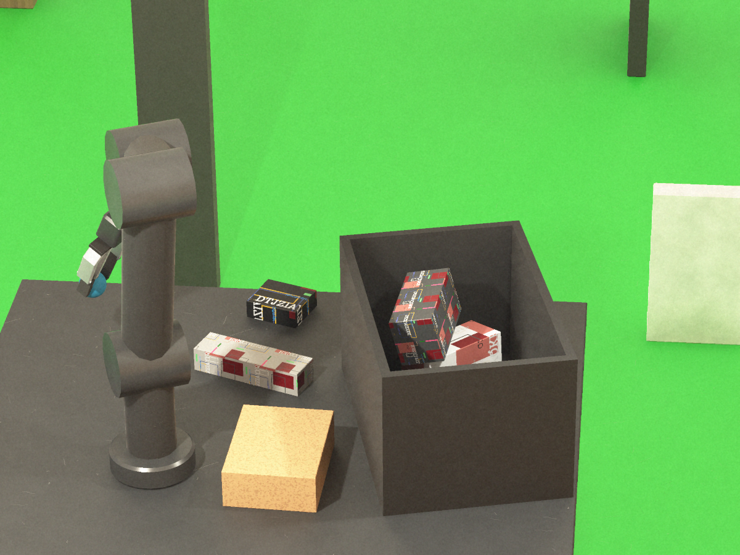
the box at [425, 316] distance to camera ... 3.72 m
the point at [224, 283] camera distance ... 5.61 m
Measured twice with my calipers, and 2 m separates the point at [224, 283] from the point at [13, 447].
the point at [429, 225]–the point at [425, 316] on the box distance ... 2.28 m
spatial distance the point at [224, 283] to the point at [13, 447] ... 2 m
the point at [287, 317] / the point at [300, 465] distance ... 0.49 m
